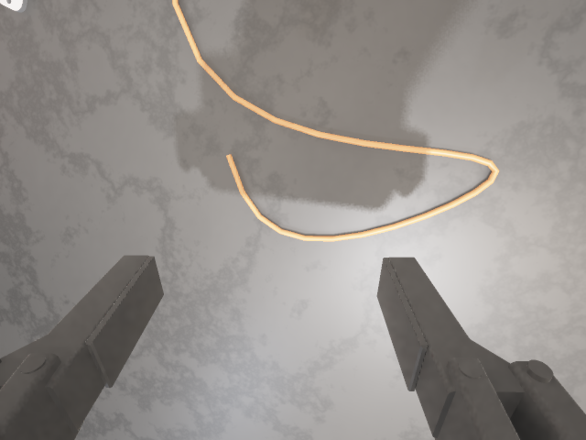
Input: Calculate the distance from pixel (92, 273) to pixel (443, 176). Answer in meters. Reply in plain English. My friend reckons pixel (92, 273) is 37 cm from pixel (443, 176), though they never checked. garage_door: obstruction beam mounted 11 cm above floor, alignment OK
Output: The direct distance between pixel (92, 273) and pixel (443, 176) works out to 0.26 meters.
